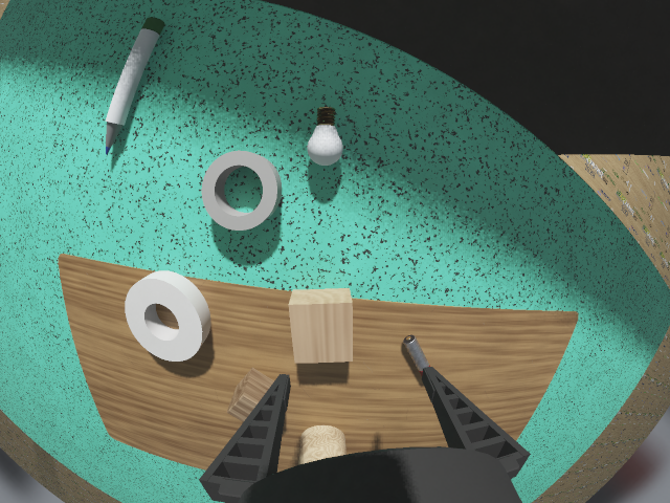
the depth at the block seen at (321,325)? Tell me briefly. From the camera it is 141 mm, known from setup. The distance between the lens and the block seen at (321,325) is 141 mm.
